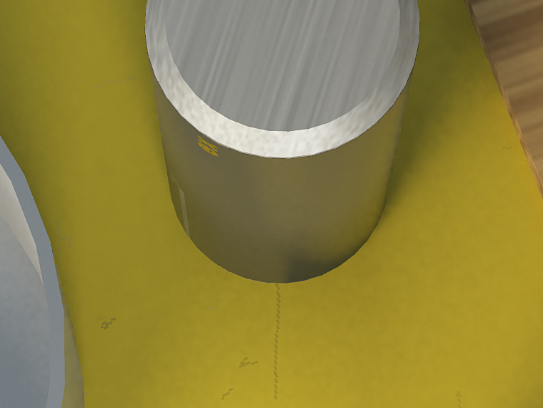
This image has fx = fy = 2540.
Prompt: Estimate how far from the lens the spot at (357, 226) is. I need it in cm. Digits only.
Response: 57.4

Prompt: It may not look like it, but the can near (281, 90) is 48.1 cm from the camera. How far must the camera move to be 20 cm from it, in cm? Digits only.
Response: 28.1

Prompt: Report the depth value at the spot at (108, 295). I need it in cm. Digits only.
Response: 60.9

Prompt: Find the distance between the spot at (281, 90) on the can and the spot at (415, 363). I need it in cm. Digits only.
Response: 14.1

